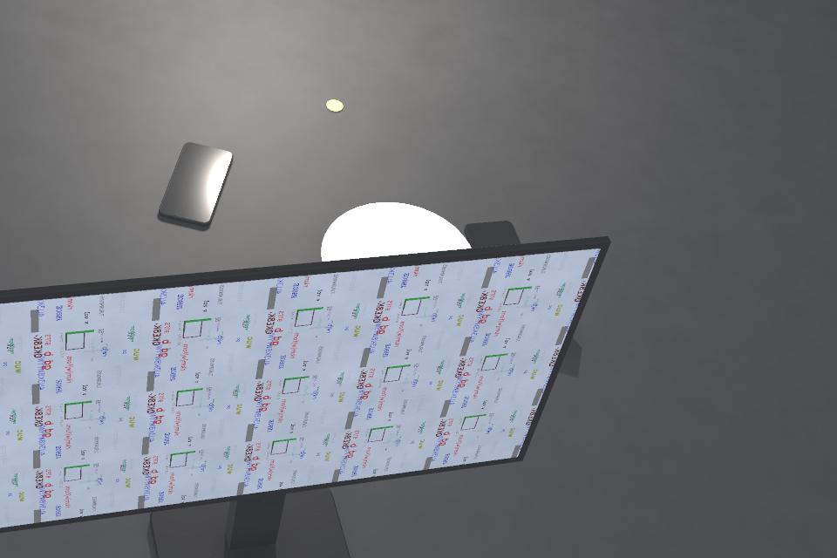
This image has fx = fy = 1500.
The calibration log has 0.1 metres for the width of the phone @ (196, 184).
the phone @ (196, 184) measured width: 0.1 metres
